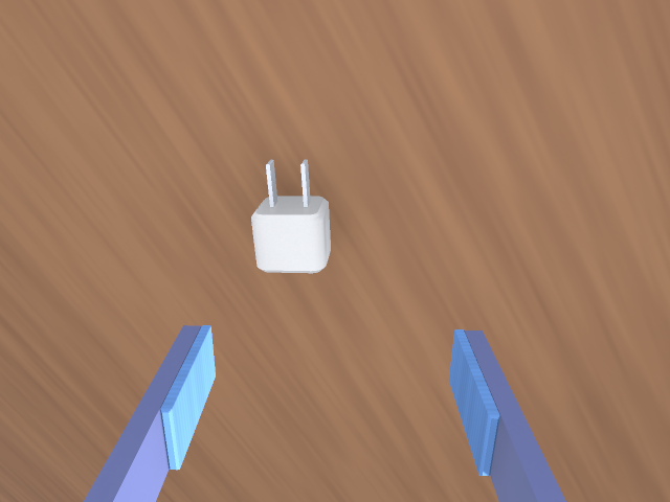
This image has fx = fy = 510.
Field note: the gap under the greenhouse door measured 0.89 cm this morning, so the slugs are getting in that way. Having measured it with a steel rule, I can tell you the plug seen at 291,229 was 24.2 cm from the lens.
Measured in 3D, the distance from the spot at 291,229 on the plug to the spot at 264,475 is 21.5 cm.
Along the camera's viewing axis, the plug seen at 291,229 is 24.2 cm out.
